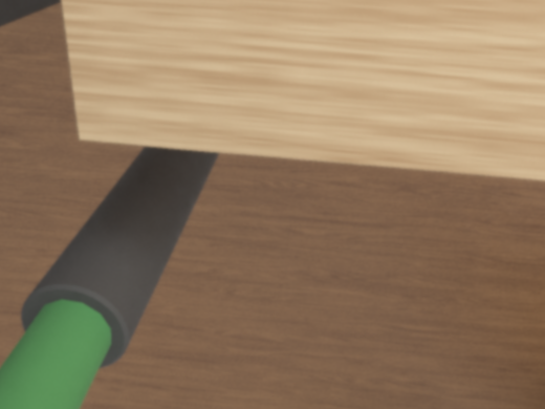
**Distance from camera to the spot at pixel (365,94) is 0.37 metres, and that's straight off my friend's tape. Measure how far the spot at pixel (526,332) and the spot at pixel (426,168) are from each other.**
About 1.342 metres

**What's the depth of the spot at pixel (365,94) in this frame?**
0.37 metres

